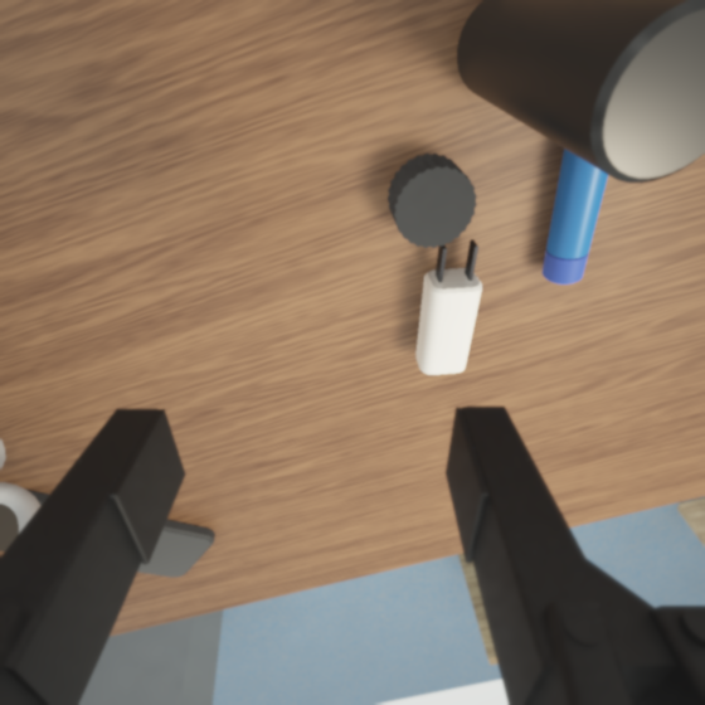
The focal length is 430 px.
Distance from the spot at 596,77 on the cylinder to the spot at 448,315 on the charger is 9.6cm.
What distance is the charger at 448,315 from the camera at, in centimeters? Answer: 15.4cm
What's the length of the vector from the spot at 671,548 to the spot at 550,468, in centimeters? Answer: 212.3cm
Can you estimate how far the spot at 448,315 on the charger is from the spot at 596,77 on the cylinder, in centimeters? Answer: 9.6cm
